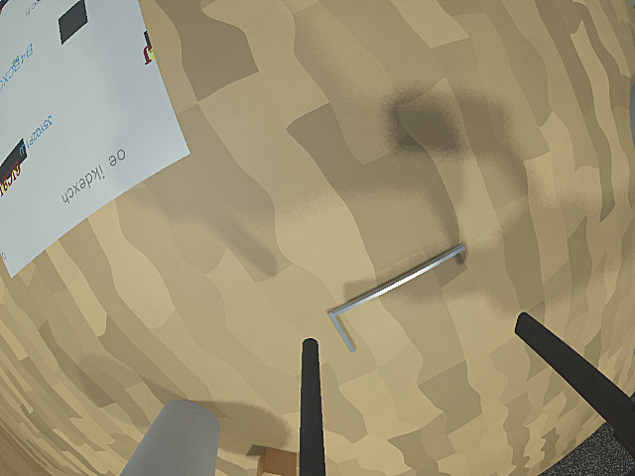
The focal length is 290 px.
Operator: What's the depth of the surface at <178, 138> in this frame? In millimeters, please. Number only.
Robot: 132
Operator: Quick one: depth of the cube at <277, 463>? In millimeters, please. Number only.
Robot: 183
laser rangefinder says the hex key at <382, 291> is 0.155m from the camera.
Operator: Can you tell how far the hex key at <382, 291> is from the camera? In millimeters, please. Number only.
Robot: 155
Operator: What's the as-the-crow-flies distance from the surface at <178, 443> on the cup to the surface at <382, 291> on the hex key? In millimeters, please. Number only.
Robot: 160
